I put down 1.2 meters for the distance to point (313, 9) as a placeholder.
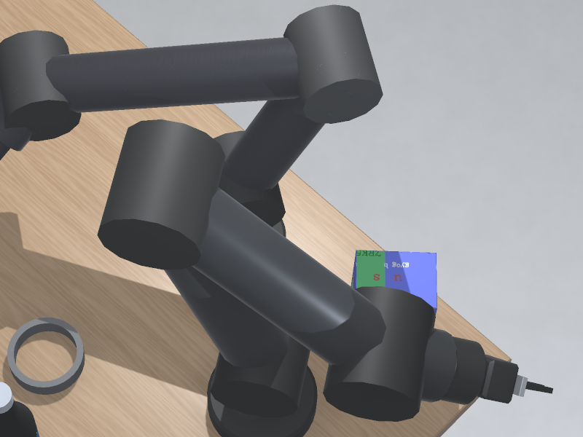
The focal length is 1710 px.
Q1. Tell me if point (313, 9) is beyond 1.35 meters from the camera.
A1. yep

